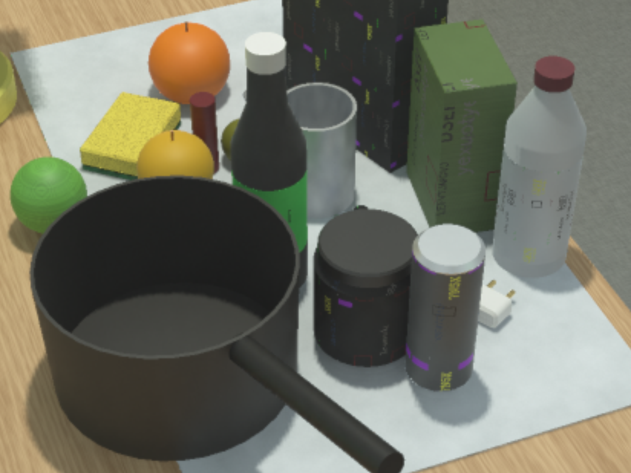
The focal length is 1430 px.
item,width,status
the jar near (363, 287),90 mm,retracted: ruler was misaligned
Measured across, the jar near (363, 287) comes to 74 mm.
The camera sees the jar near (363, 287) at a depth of 1071 mm.
